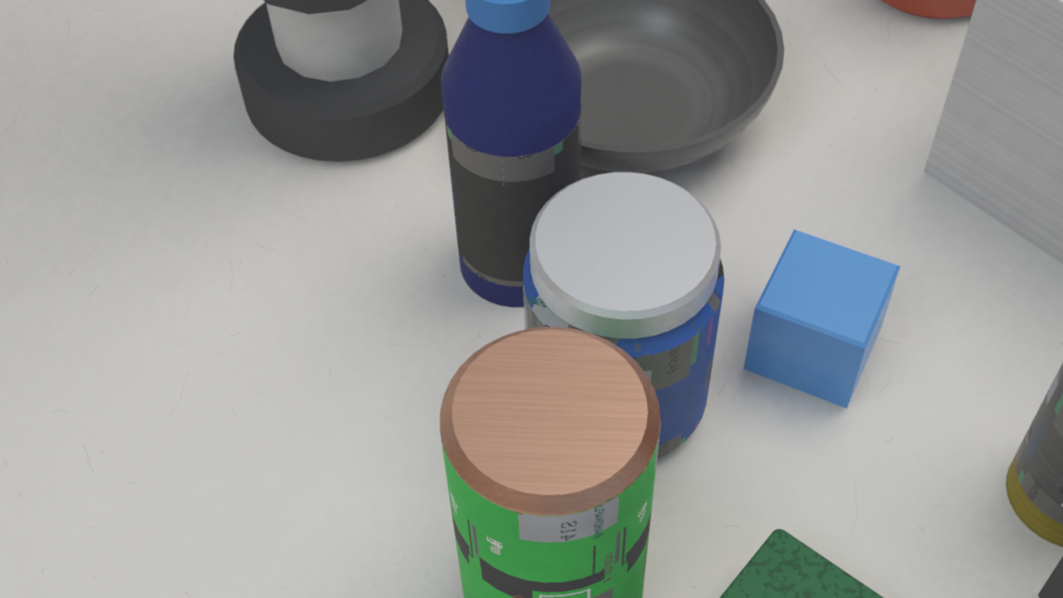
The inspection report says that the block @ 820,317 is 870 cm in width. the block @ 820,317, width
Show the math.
870 cm can't be right, so I'll go by the picture.
Distance from the camera ≈ 51.3 cm
Opposite edges: (761, 294), (876, 338)
Span in pixels = √((876 - 761)² + (338 - 294)²) = 123 px
Focal length ≈ 1340 px
True span = distance from the camera · span in pixels / focal length = 51.3 · 123 / 1340 = 4.7 cm
